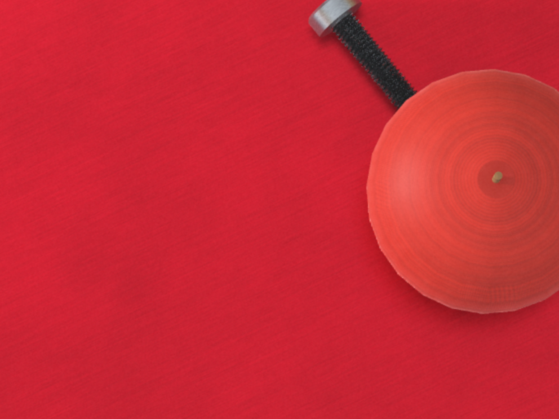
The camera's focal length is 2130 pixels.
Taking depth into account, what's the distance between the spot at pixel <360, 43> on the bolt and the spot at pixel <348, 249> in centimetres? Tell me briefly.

Straight line: 7.2 centimetres.

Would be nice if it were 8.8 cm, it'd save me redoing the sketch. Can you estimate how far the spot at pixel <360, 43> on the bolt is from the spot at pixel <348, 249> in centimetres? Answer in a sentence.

I get 7.2 centimetres.

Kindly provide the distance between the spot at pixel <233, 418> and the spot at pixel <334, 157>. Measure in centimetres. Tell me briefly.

9.7 centimetres or so.

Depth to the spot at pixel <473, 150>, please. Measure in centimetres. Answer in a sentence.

It's 67 centimetres away.

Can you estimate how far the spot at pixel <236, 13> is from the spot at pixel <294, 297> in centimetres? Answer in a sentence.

My estimate is 10.3 centimetres.

